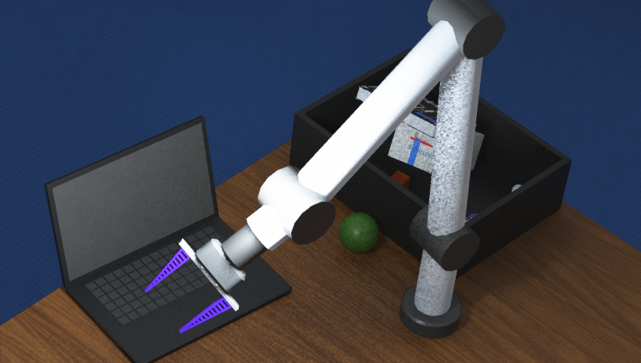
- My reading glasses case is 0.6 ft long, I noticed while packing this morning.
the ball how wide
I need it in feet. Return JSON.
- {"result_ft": 0.2}
